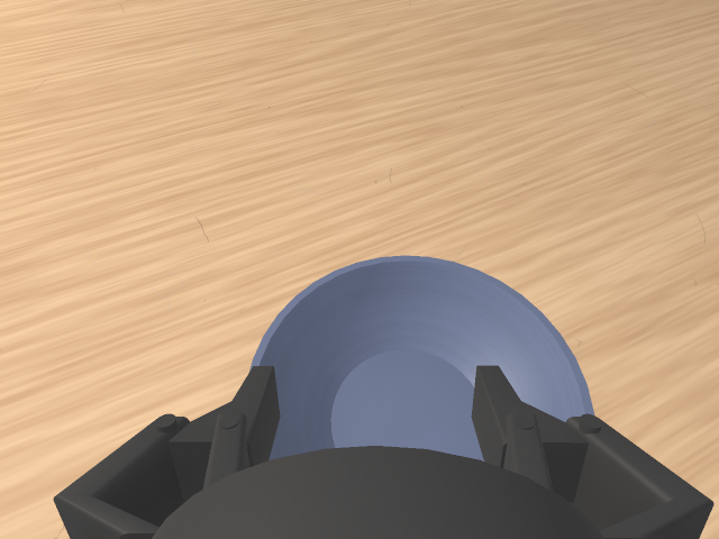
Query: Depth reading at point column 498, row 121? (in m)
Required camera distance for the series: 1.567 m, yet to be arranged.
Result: 0.313 m
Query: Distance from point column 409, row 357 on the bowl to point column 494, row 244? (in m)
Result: 0.086 m
